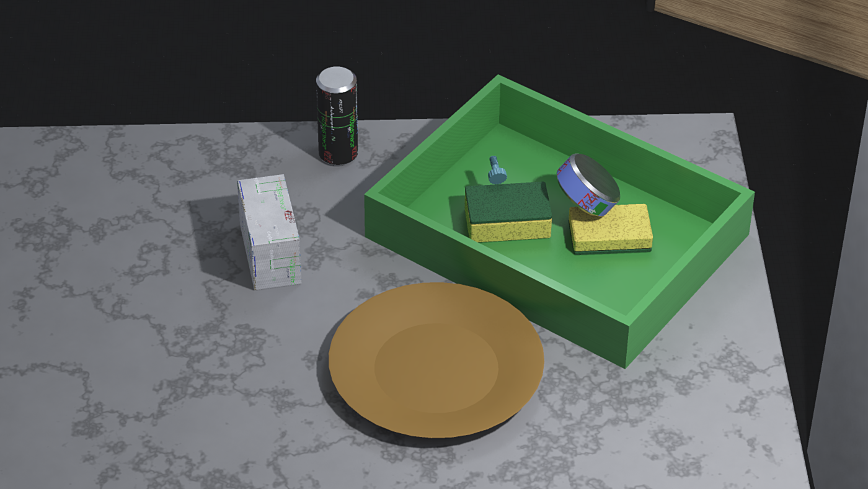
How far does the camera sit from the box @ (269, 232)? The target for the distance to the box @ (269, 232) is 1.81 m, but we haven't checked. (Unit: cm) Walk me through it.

Real size ≈ 14.5 cm
Opposite edges: (258, 177), (281, 286)
Apparent size = √((281 - 258)² + (286 - 177)²) = 111 px
Focal length ≈ 2360 px
Depth = focal length × real size / apparent size = 2360 × 14.5 / 111 = 308.3 cm
